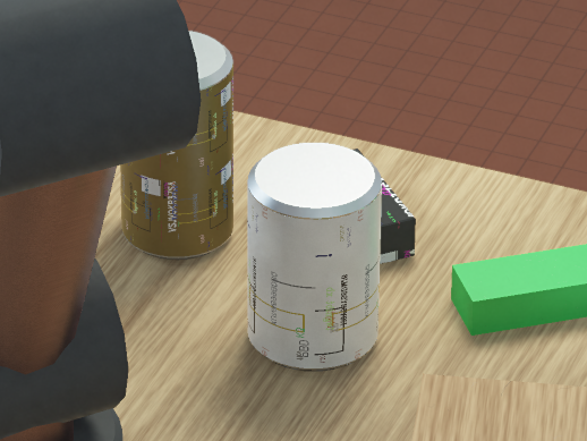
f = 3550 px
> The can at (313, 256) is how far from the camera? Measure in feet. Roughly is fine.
6 ft
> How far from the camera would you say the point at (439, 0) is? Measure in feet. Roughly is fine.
12 ft
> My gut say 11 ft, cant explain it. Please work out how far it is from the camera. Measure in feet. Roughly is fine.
12 ft
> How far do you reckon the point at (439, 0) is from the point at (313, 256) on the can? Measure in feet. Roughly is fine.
5 ft
